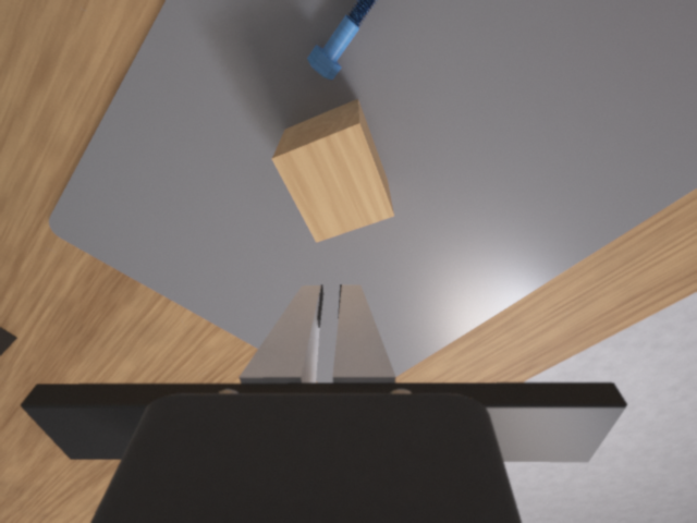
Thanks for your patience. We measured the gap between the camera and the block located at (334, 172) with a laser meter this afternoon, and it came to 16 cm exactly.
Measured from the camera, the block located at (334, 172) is 16 cm away.
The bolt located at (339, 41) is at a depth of 15.8 cm.
